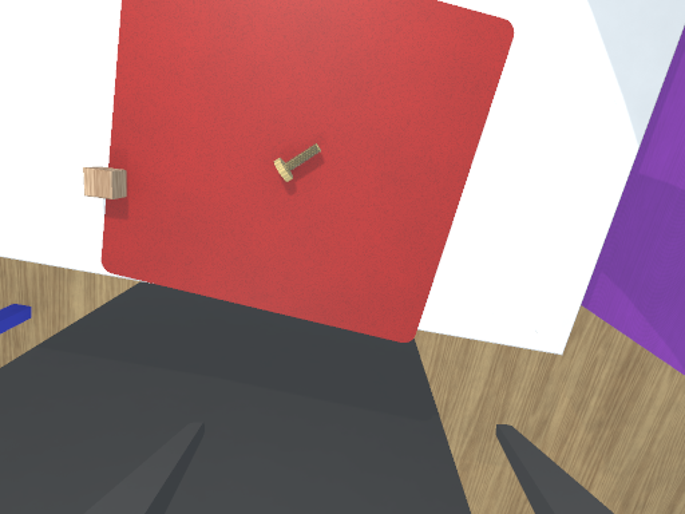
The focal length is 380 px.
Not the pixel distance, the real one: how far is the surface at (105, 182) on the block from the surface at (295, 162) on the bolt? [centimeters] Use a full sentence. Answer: In the real scene, the surface at (105, 182) on the block and the surface at (295, 162) on the bolt are separated by 18.9 cm, point to point.
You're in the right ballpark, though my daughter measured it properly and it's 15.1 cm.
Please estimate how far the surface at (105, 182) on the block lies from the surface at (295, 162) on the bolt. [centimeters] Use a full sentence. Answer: The vector from the surface at (105, 182) on the block to the surface at (295, 162) on the bolt has a length of 15.1 cm.
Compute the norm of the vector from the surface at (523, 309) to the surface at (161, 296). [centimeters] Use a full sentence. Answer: The 3D distance between the surface at (523, 309) and the surface at (161, 296) comes to 85.6 cm.
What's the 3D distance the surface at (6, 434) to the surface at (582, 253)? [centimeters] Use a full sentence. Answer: As the crow flies, the surface at (6, 434) to the surface at (582, 253) is 69.9 cm.
